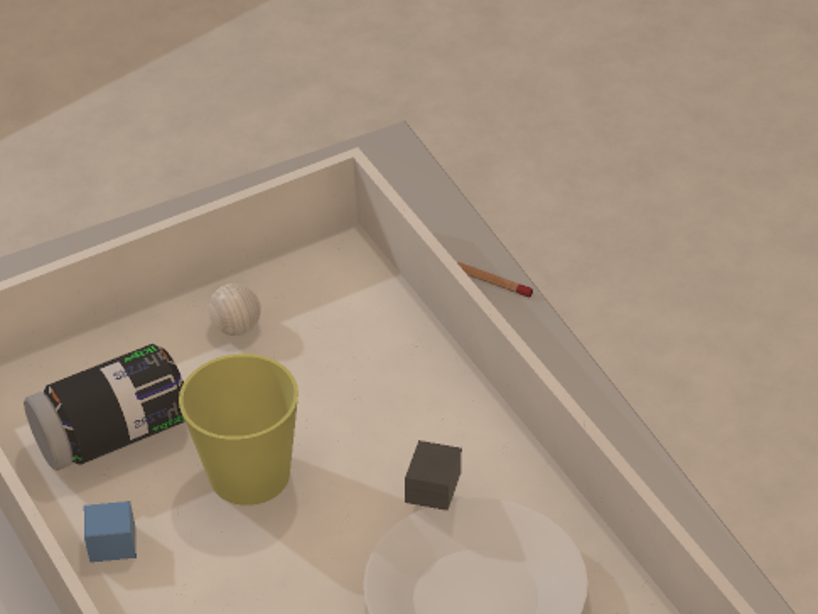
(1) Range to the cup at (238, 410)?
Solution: Its depth is about 164 cm.
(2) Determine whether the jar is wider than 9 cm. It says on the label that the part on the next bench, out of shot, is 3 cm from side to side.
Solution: No
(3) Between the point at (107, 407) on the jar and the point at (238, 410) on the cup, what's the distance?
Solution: 10 cm or so.
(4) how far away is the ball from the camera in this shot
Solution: Maybe 172 cm.
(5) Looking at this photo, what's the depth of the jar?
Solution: I'd estimate 162 cm.
